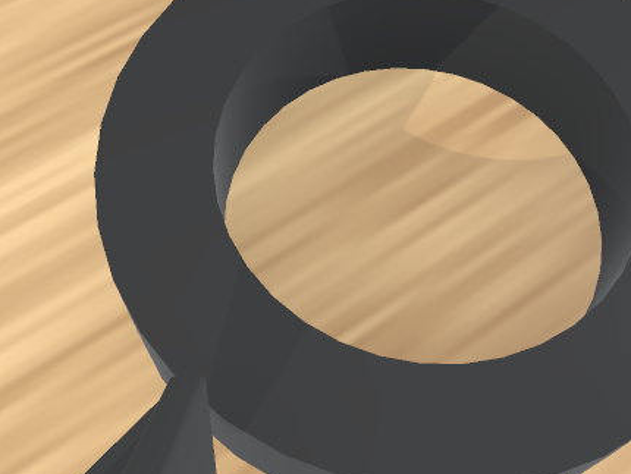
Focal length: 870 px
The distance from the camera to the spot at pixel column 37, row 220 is 17 centimeters.
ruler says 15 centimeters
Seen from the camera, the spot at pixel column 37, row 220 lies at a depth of 15 centimeters.
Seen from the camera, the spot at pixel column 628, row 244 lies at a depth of 13 centimeters.
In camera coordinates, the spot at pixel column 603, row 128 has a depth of 14 centimeters.
